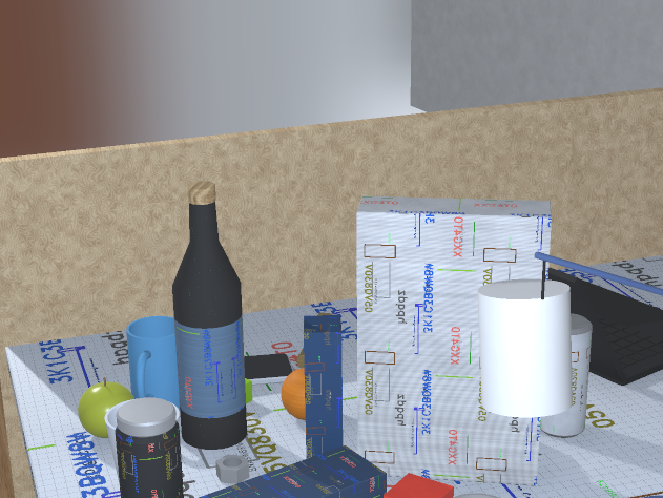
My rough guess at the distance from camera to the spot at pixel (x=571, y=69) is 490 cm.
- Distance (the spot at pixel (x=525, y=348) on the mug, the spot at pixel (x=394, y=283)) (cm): 19
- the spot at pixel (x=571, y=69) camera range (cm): 545
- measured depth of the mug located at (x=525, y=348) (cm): 115
